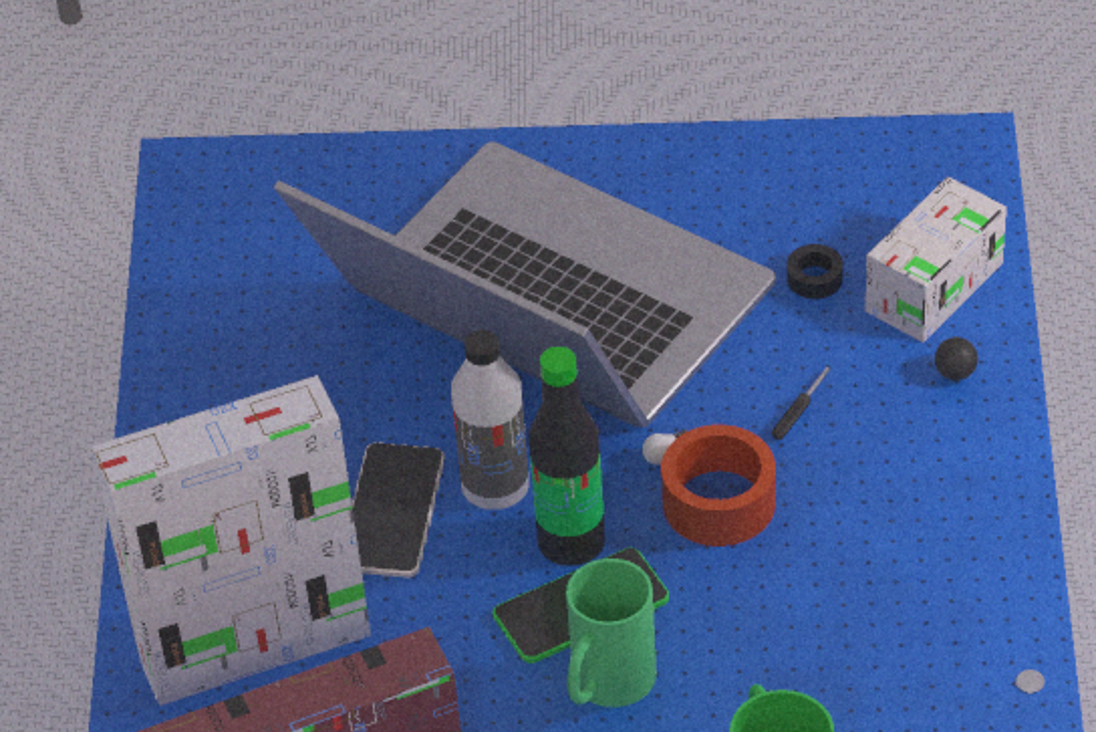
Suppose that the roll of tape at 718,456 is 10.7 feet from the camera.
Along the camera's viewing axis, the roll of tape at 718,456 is 10.7 feet out.
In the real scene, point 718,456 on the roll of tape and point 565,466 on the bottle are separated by 0.7 feet, point to point.
